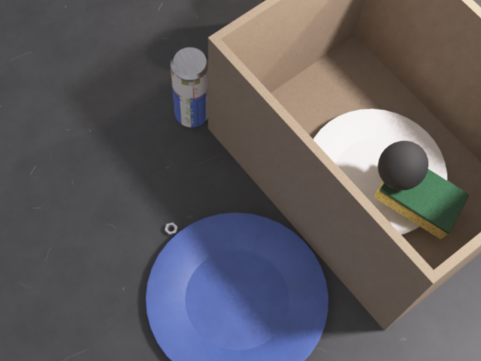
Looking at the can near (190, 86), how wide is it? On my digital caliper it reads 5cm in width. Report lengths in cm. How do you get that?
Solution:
Real size = 5.0 cm (as stated)
There's nothing to calculate: the width is 5.0 cm.
